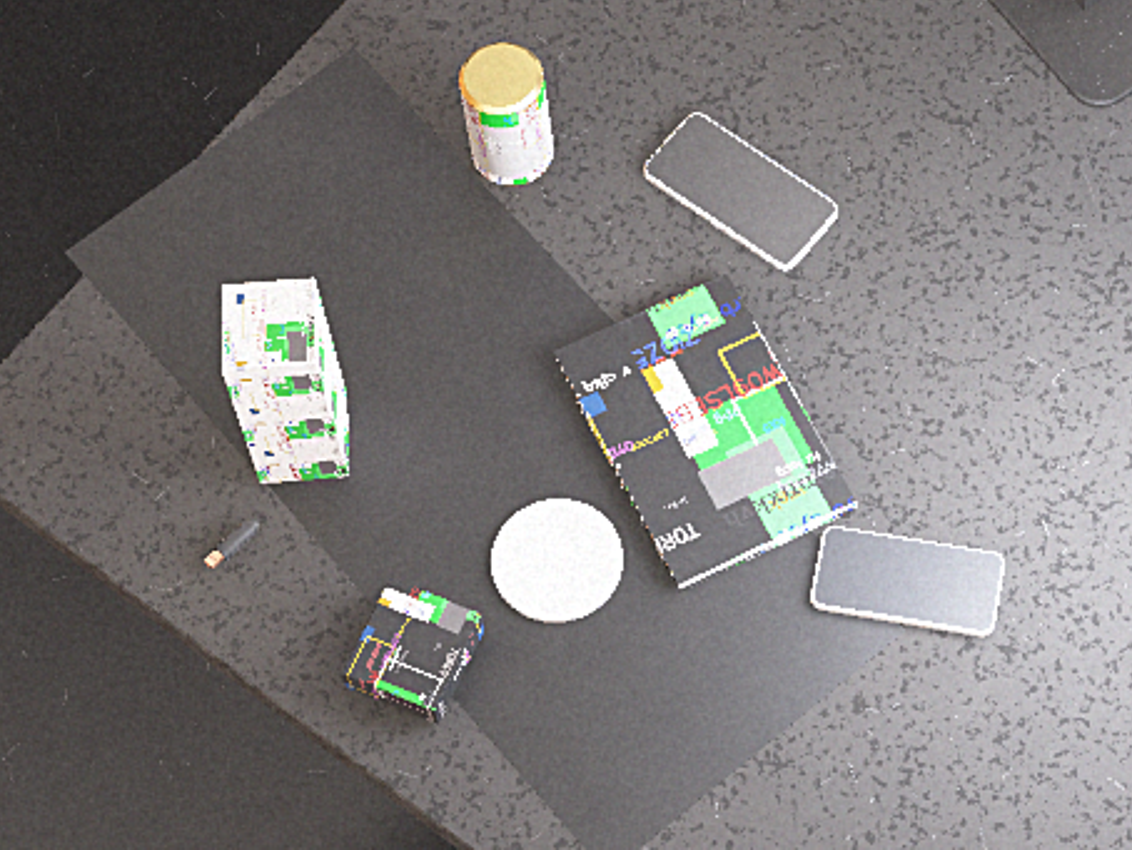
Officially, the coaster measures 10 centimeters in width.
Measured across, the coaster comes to 10 centimeters.
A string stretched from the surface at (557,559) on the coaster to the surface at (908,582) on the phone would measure 28 centimeters.
